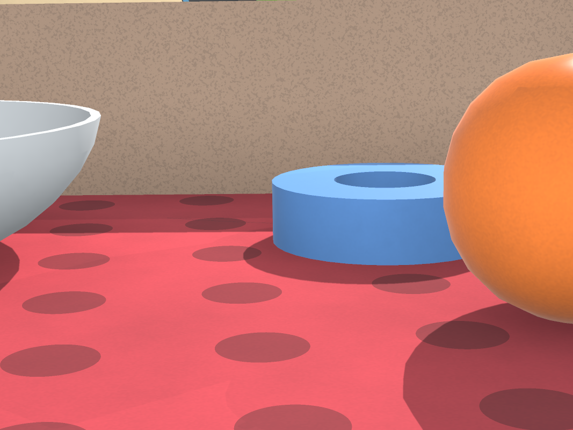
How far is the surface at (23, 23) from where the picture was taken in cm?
About 40.9 centimetres.
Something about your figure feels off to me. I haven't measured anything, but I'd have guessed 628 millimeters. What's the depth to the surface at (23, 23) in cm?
About 40.9 centimetres.
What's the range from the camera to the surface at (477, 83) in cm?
About 40.7 centimetres.
